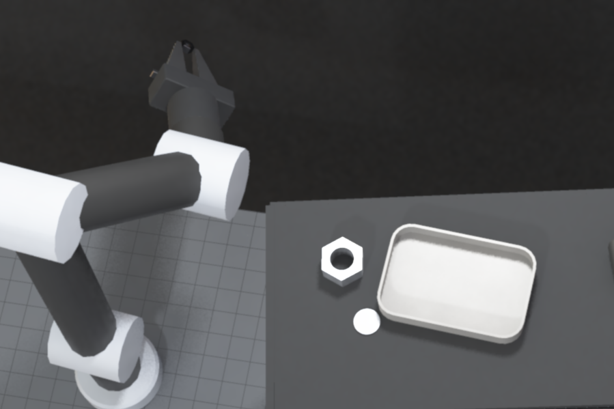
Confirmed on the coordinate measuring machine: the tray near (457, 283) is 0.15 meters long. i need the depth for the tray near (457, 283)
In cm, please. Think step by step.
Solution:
Actual size = 15.0 cm, as given
Edges: (383, 267), (529, 298)
Size in pixels = √((529 - 383)² + (298 - 267)²) = 149 px
Focal length ≈ 1610 px
Distance from the camera = focal length × actual size / size in pixels = 1610 × 15.0 / 149 = 162.1 cm
